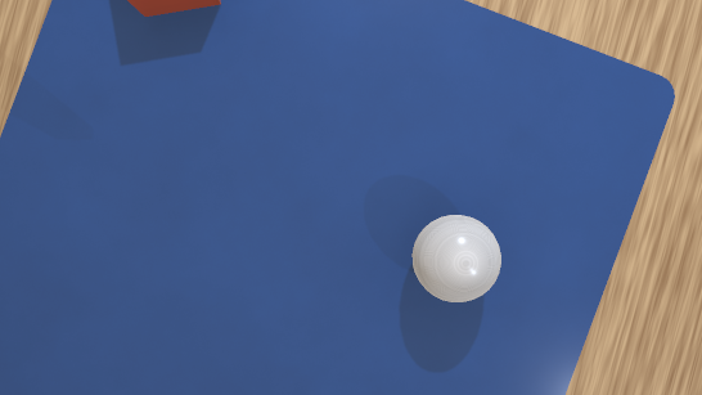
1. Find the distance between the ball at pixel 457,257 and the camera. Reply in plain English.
The camera is 23.3 cm from the ball at pixel 457,257.
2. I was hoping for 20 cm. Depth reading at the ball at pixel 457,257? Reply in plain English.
23.3 cm from the camera.
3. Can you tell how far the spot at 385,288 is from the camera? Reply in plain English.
Looks like 27.4 cm.
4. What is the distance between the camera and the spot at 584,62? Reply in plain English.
Looks like 27.7 cm.
